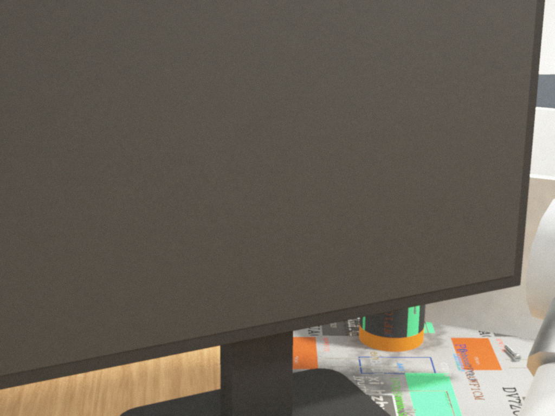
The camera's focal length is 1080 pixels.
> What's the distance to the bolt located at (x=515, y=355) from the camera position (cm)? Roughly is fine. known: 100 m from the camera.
100 m can't be right. It looks like about 104cm.
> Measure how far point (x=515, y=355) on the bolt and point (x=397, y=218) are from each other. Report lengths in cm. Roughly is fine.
24cm.
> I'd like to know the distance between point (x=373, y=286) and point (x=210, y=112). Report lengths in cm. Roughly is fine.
22cm.
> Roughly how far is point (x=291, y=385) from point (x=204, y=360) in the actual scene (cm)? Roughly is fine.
16cm.
